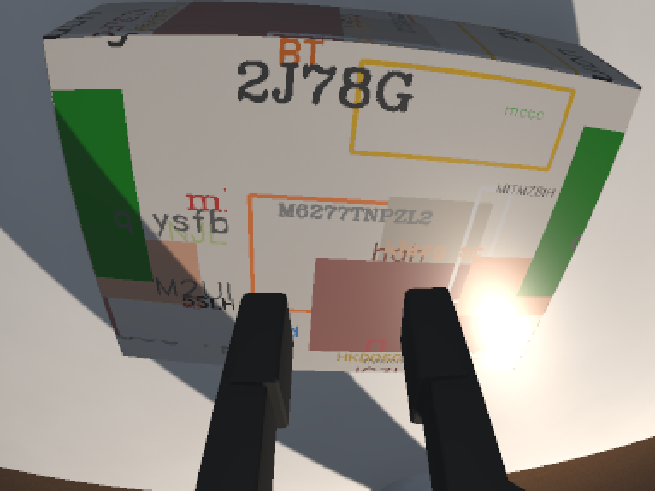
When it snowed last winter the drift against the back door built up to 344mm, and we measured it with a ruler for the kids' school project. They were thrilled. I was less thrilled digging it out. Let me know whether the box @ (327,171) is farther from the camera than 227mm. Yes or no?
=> No.
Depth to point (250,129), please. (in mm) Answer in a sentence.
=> The range from the camera to point (250,129) is 124mm.
